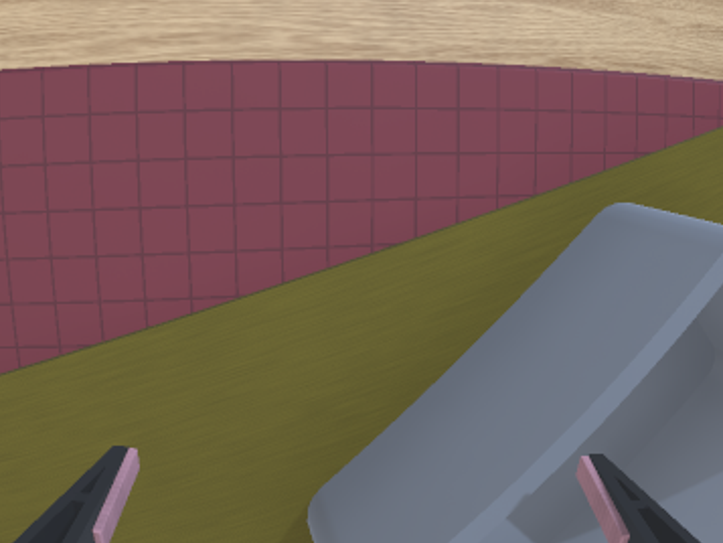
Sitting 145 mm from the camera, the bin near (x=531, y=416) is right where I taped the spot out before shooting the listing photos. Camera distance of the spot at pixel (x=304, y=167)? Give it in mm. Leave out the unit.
164

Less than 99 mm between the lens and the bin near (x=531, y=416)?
No

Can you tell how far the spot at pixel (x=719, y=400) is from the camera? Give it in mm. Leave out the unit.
196

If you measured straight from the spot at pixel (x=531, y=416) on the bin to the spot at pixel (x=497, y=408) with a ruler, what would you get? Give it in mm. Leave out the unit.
12

